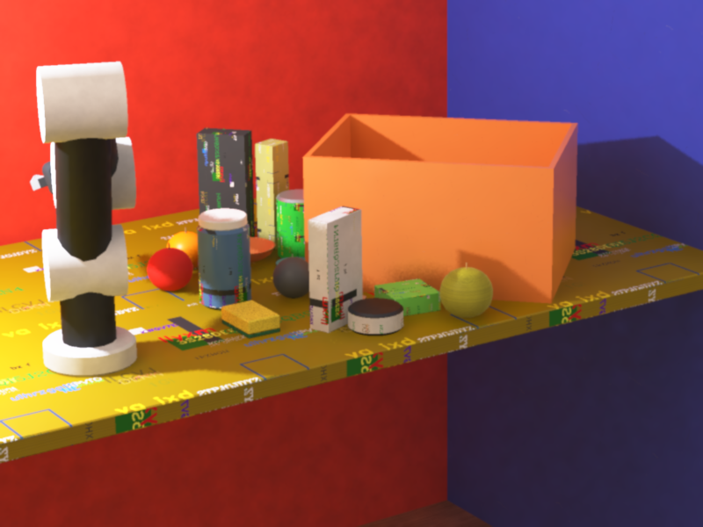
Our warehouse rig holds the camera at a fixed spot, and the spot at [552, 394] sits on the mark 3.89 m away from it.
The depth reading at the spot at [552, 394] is 3.89 m.
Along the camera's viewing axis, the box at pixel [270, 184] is 3.46 m out.
